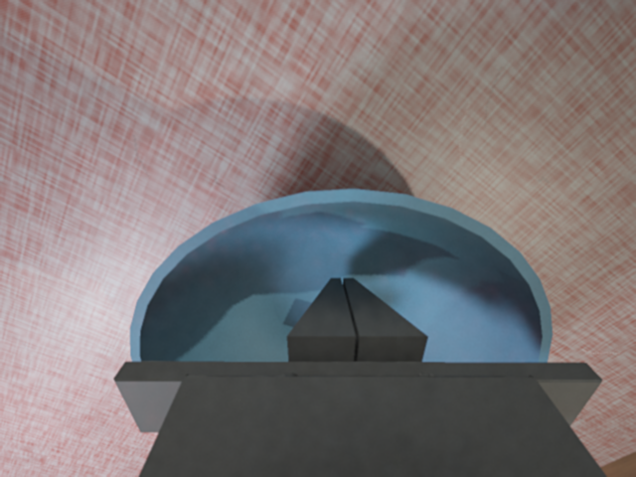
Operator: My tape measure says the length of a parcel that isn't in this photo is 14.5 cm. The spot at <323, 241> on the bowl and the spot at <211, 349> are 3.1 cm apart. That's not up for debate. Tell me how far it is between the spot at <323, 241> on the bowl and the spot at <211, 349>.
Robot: 3.1 cm
